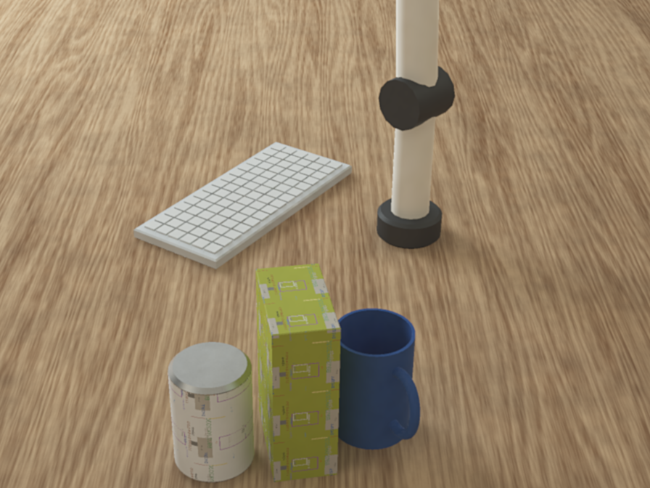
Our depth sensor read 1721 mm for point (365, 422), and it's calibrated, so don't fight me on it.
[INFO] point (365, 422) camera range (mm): 1721
